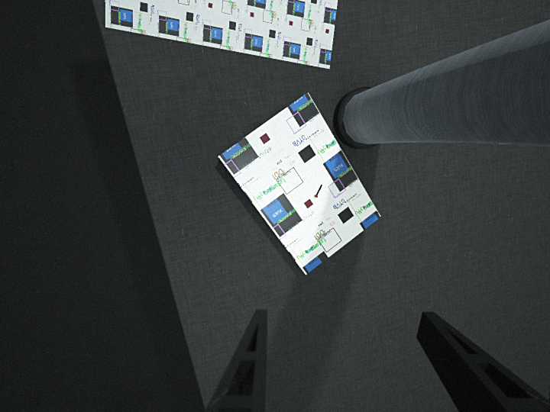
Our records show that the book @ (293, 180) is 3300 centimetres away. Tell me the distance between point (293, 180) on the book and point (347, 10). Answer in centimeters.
25.8 centimetres
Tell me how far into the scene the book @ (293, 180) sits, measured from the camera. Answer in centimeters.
3300 centimetres can't be right. It looks like about 39.1 centimetres.
